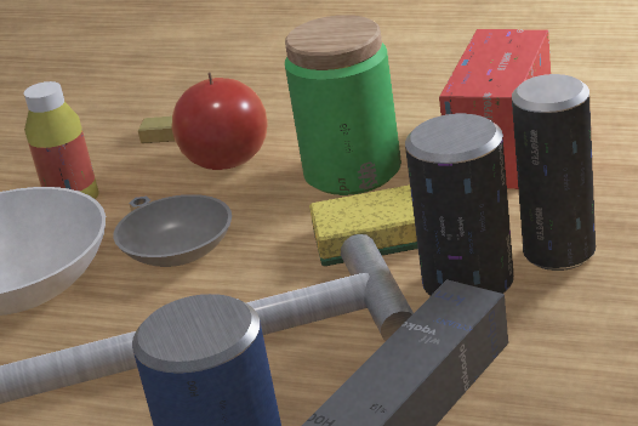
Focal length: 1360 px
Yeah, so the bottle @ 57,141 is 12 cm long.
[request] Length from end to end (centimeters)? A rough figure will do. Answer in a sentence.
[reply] It's 12 cm long.
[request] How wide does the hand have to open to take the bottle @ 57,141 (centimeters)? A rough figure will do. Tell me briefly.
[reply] 6 cm
